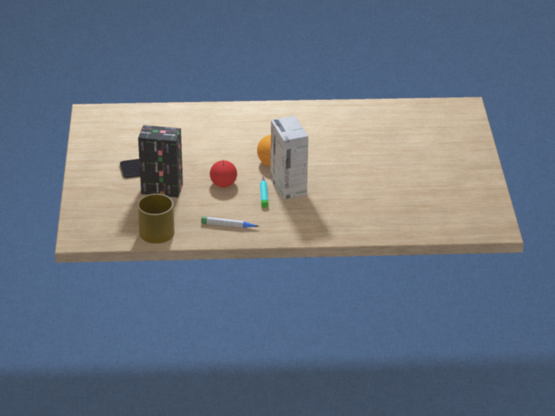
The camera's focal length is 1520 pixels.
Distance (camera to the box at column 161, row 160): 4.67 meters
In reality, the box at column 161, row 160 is 0.13 meters wide.
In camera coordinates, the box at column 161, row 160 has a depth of 4.67 meters.
